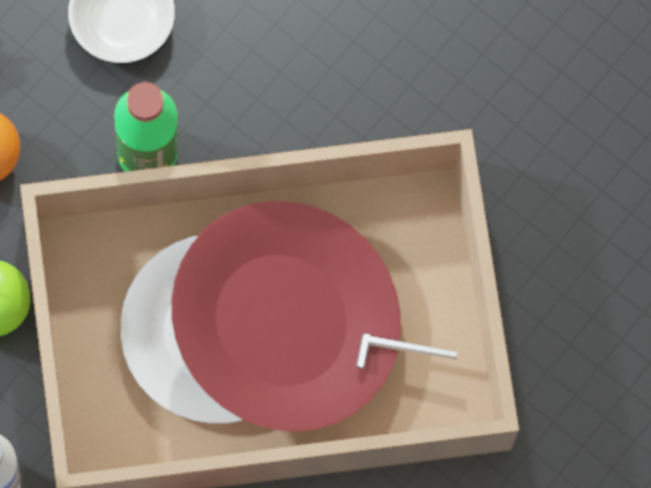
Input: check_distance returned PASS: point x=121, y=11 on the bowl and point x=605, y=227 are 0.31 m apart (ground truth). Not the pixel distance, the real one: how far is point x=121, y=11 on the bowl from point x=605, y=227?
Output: 0.31 m
